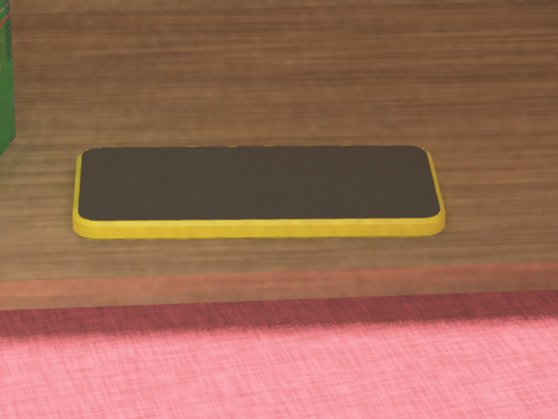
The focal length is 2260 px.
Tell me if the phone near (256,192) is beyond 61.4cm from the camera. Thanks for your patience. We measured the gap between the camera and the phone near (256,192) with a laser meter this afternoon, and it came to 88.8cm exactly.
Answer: Yep
